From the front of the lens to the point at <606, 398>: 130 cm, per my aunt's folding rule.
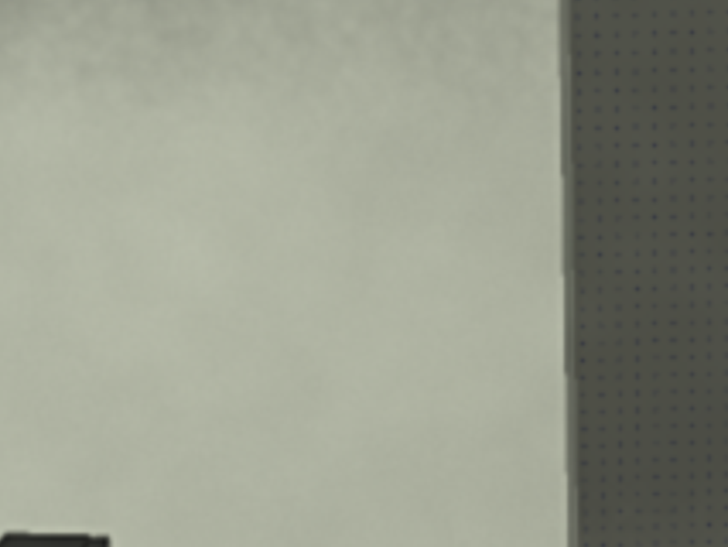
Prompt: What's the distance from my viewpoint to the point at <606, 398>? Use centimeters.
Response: 130

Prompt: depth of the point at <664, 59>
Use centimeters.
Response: 123.1

